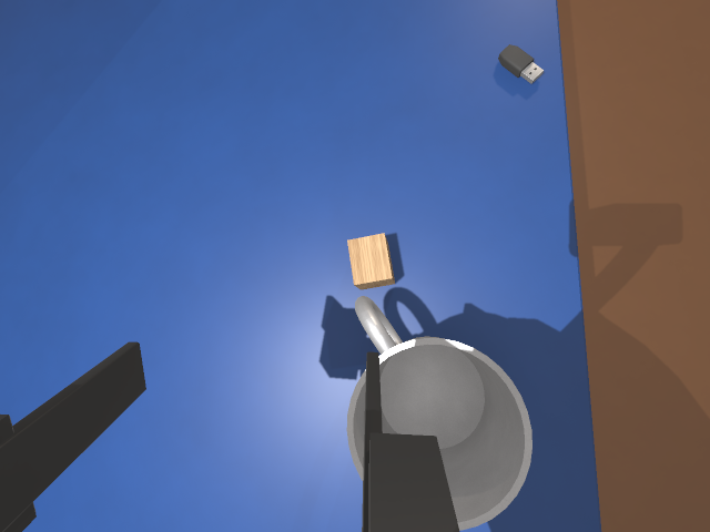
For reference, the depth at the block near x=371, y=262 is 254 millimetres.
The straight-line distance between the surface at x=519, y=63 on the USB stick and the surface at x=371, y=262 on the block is 197 millimetres.
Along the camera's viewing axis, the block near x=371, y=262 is 254 millimetres out.
